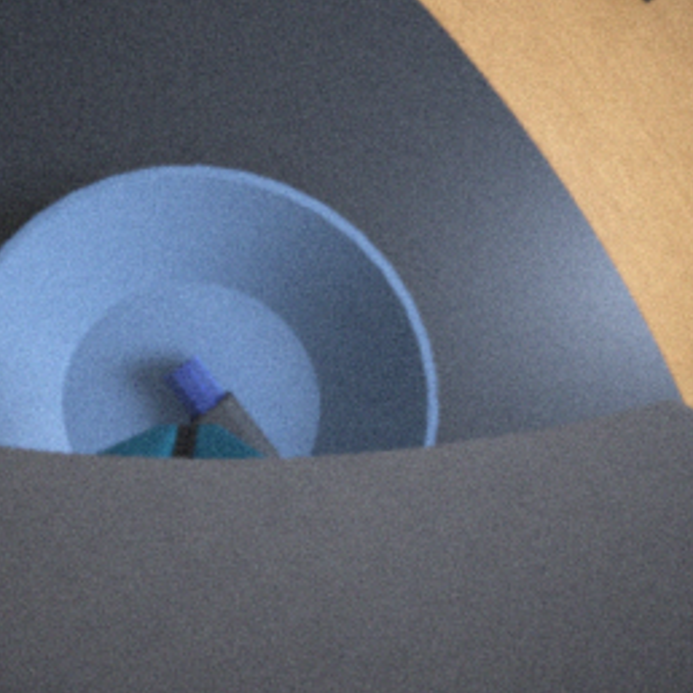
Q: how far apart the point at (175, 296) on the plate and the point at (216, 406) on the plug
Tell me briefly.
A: 3.7cm or so.
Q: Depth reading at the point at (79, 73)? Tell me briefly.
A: Somewhere near 14.5cm.
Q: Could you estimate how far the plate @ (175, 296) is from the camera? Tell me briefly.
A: Approximately 15.7cm.
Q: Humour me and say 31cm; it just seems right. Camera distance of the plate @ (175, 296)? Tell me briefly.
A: 15.7cm, roughly.
